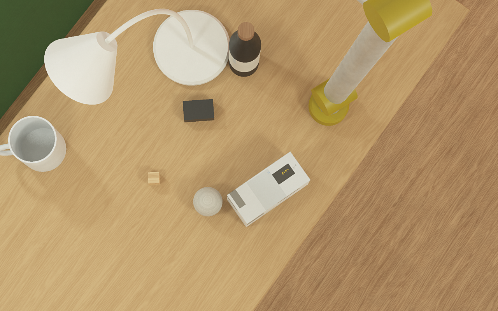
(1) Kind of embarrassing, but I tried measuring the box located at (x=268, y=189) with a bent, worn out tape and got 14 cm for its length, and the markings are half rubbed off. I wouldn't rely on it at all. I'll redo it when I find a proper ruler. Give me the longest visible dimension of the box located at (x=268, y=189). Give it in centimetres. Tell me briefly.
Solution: Probably 15 cm.
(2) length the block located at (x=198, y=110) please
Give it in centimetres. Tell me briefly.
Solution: I'd put the block located at (x=198, y=110) at 6 cm.
